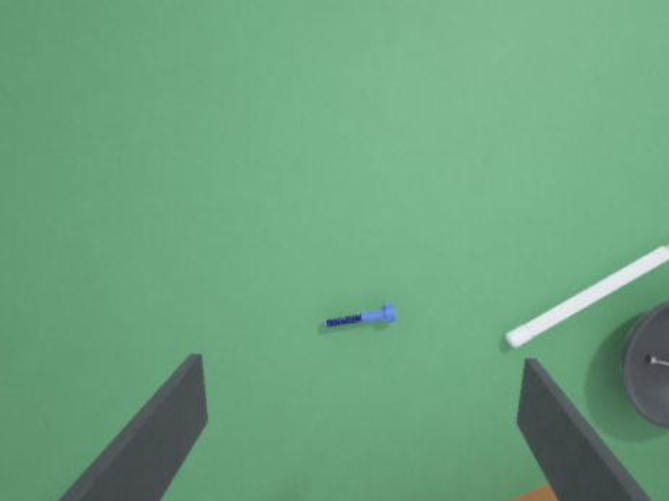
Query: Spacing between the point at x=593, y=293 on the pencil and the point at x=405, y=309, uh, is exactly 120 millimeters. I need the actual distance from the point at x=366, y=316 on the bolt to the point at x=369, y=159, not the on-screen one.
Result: 91 millimeters.
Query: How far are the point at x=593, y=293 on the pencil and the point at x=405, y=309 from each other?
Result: 120 millimeters.
